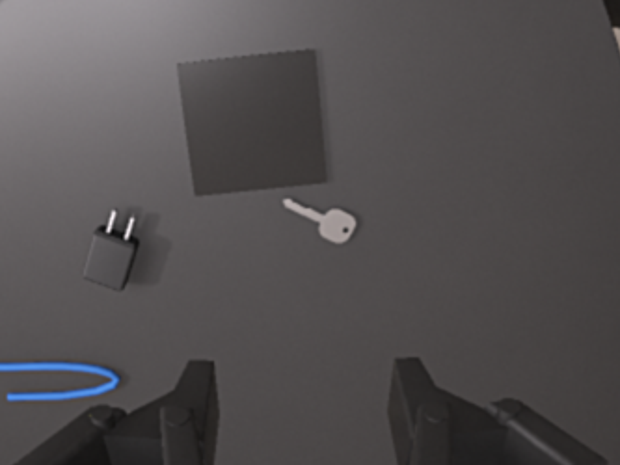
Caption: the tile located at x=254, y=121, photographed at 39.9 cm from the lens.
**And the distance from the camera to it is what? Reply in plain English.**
The stated value is 39.9 cm.

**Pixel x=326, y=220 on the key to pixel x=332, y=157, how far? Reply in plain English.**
4.5 cm

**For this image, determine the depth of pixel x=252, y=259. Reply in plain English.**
It's 43.7 cm away.

